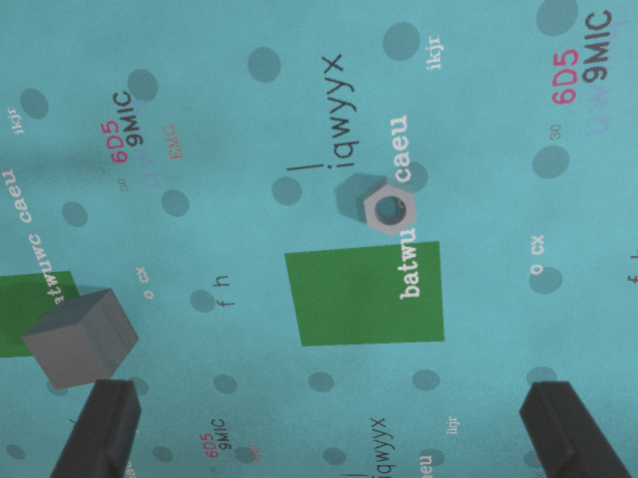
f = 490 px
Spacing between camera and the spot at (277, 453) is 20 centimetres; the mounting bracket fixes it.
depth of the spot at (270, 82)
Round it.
Around 14 centimetres

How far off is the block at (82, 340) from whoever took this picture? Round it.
Around 16 centimetres

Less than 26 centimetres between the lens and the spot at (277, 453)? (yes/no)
Yes

